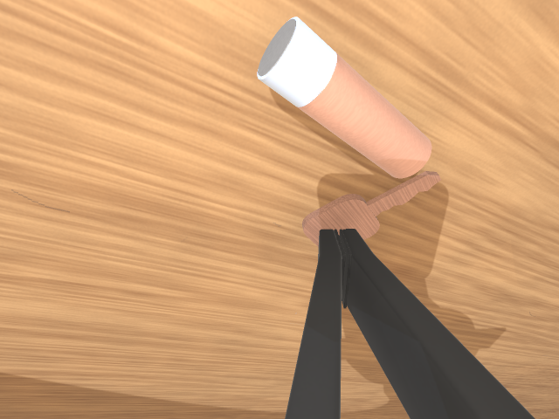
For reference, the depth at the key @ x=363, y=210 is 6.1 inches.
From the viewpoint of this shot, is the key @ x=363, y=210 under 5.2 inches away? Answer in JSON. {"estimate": false}
